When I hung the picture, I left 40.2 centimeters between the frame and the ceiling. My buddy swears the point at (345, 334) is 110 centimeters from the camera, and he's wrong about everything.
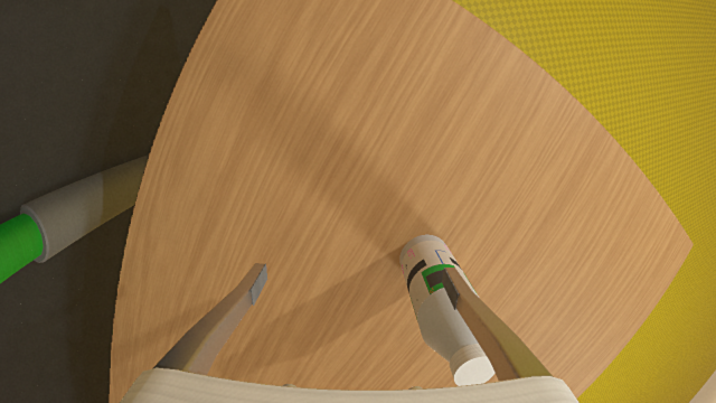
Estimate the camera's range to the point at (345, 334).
Approx. 37.8 centimeters
